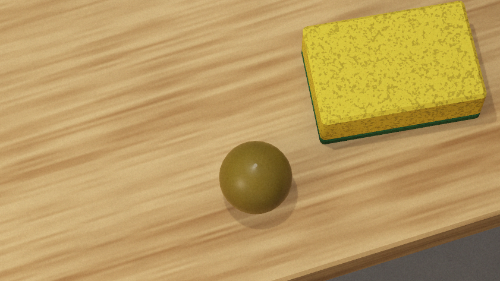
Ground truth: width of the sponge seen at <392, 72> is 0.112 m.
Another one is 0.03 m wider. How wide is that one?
0.142 m
